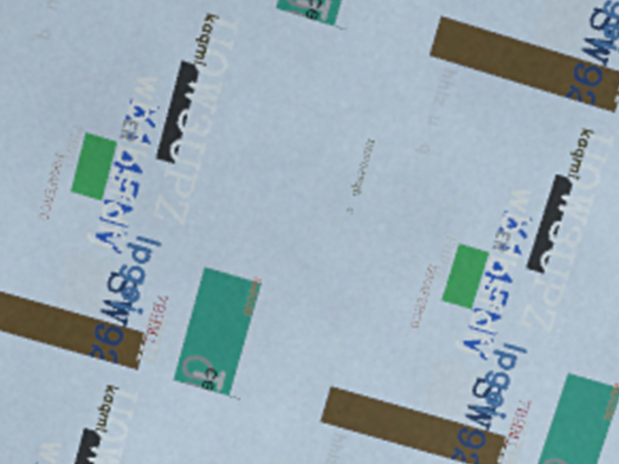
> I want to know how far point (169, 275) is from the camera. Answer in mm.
233
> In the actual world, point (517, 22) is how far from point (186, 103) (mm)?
64
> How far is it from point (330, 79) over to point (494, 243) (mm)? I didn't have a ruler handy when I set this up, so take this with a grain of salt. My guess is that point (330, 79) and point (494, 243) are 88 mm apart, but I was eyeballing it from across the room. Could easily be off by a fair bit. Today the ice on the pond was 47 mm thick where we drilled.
44
